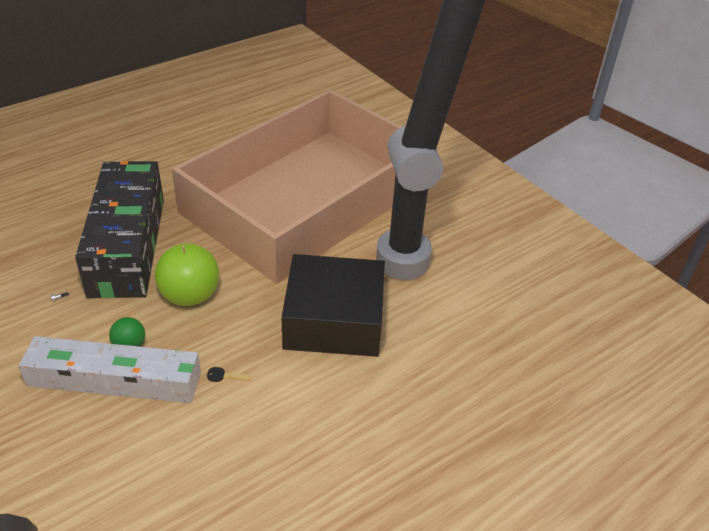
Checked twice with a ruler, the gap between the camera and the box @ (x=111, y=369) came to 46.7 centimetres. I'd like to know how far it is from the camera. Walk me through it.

Depth = 46.7 cm (given)
So the depth is 46.7 cm.
